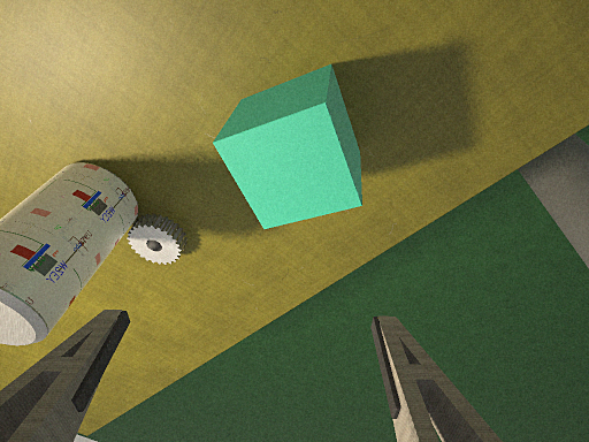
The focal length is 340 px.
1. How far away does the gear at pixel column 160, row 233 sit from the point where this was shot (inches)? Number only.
11.3
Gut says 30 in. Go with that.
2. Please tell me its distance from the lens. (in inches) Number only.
11.3
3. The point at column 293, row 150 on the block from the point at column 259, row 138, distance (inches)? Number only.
0.7
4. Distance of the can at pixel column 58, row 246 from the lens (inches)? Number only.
8.3
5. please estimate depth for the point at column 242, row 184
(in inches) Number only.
7.4
